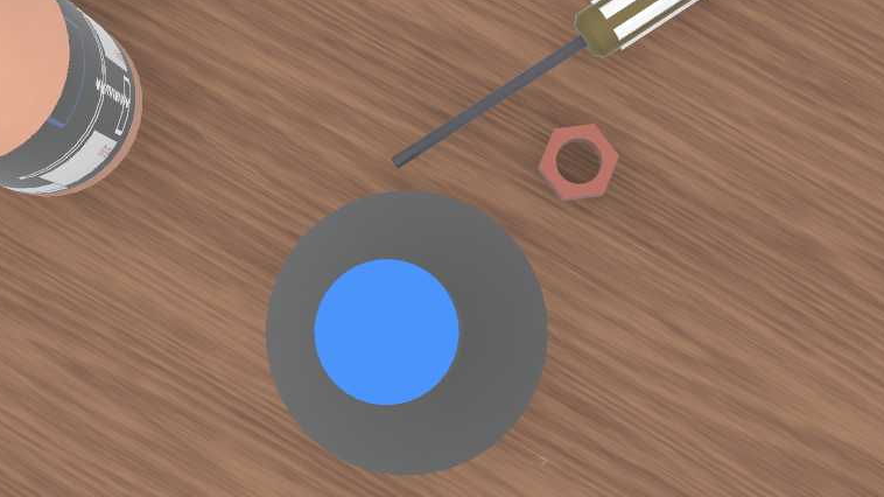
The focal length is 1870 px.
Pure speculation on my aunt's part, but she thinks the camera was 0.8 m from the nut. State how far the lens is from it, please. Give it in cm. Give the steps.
Real size ≈ 2.5 cm
Opposite edges: (545, 149), (610, 175)
Size in pixels = √((610 - 545)² + (175 - 149)²) = 70 px
Depth = focal length · real size / size in pixels = 1870 · 2.5 / 70 = 66.8 cm
